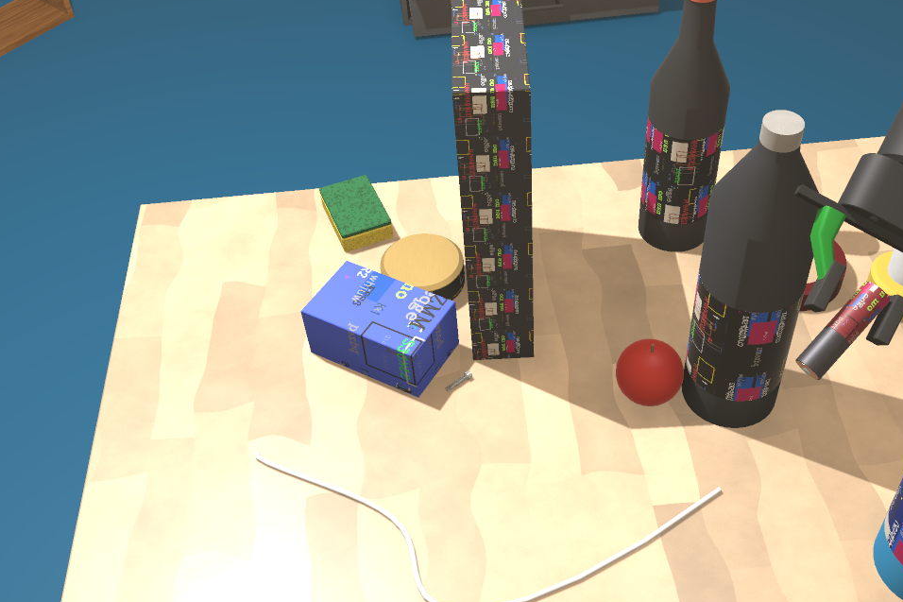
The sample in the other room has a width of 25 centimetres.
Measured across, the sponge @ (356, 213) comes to 5.9 centimetres.
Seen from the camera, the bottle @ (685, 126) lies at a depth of 98.2 centimetres.
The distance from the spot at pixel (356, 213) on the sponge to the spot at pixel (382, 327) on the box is 20.6 centimetres.
